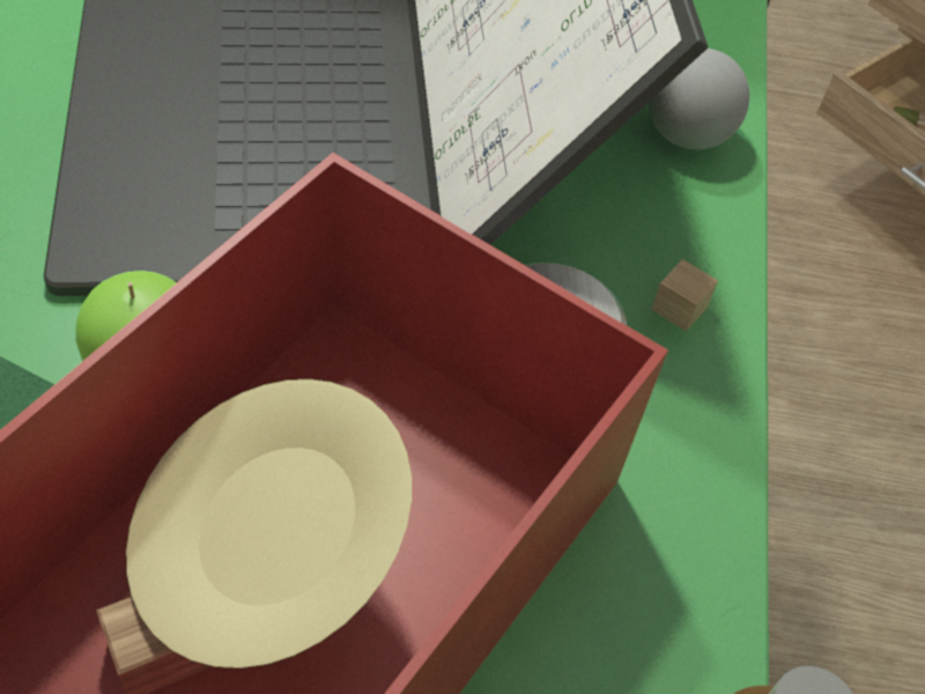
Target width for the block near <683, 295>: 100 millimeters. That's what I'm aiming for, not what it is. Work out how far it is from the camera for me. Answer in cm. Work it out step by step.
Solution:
Real span ≈ 3.2 cm
Edge pixels: (662, 281), (706, 308)
Span in pixels = sqrt((706 - 662)^2 + (308 - 281)^2) = 52 px
Focal length ≈ 1170 px
Distance = focal length * real span / span in pixels = 1170 * 3.2 / 52 = 72.0 cm
